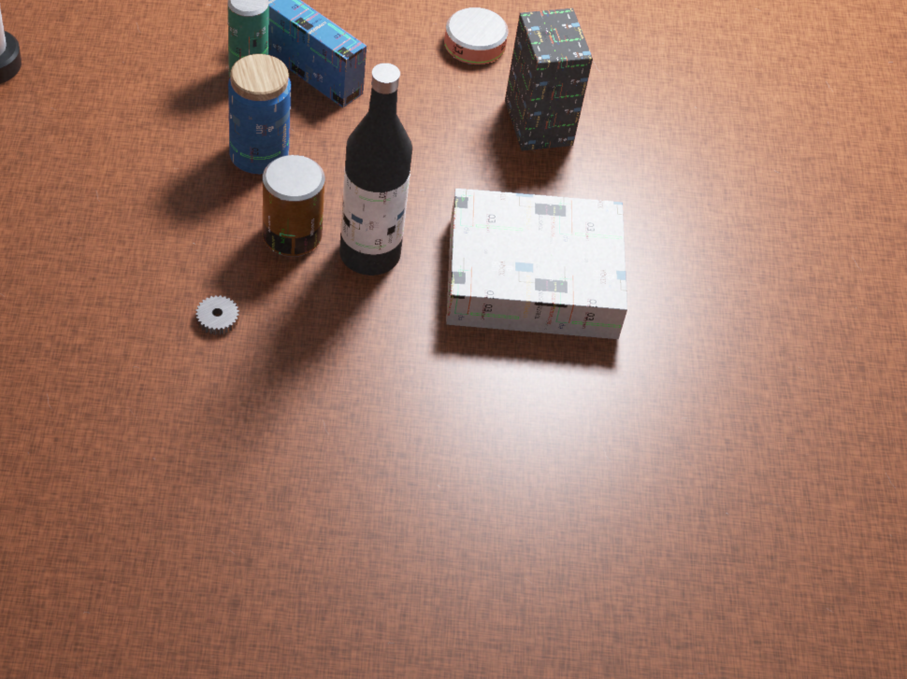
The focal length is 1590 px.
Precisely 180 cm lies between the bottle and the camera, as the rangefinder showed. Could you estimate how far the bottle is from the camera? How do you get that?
Depth = 180.0 cm (given)
There's nothing to calculate: the depth is 180.0 cm.
